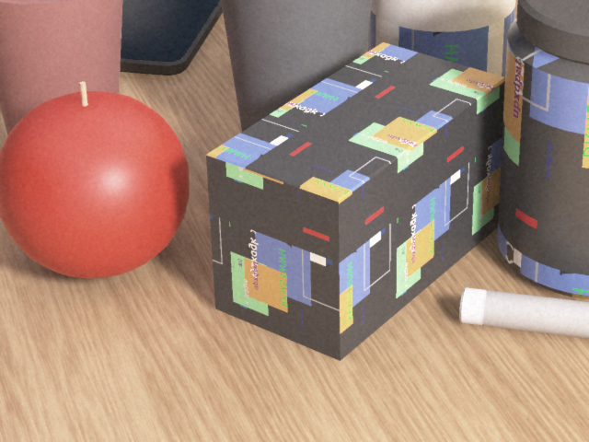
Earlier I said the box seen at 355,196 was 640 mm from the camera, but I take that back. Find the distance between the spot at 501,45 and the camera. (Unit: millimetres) 793 mm
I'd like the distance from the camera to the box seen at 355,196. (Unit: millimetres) 613 mm
